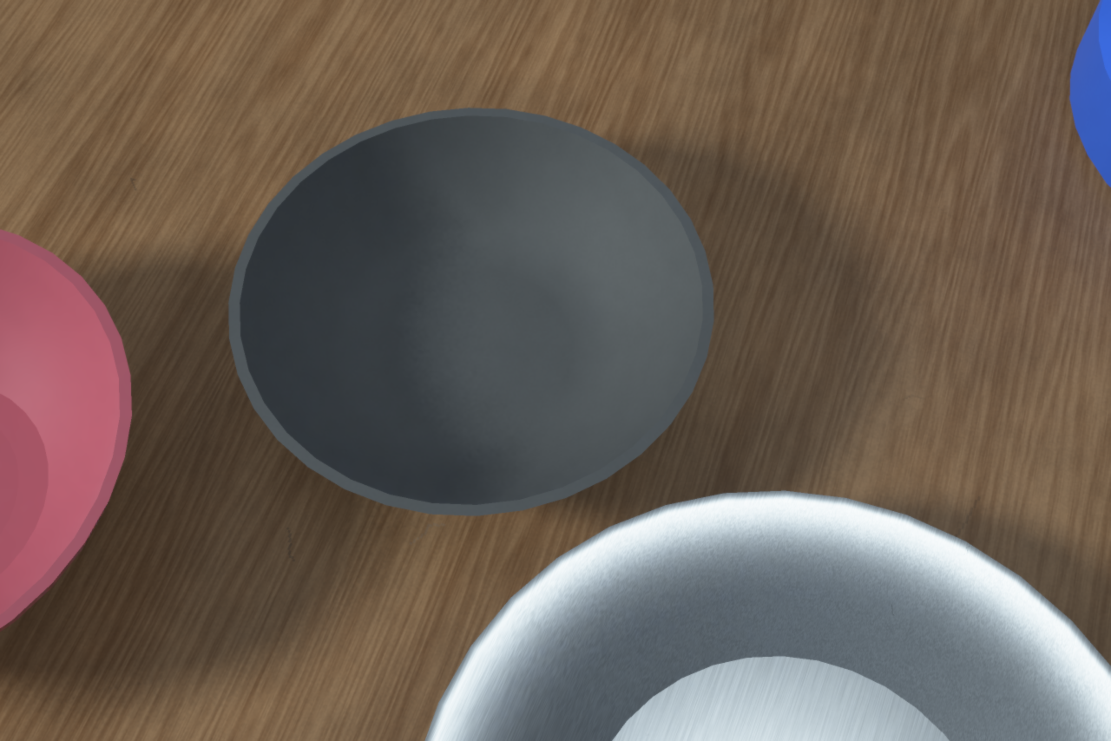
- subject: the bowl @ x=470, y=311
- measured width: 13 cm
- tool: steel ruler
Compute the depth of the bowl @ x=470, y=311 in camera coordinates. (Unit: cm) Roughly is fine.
41 cm

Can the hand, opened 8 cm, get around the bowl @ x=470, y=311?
No

